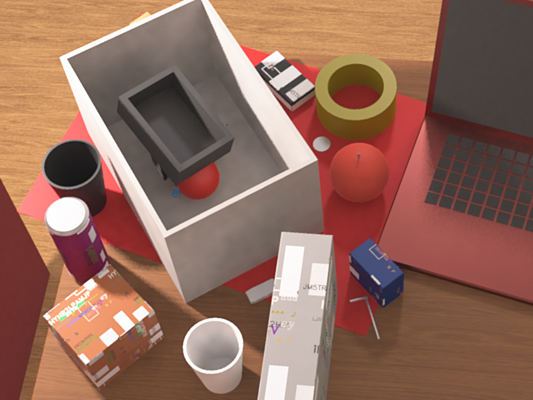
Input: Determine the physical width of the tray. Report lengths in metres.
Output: 0.1 m
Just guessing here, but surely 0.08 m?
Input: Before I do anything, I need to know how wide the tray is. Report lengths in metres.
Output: 0.1 m
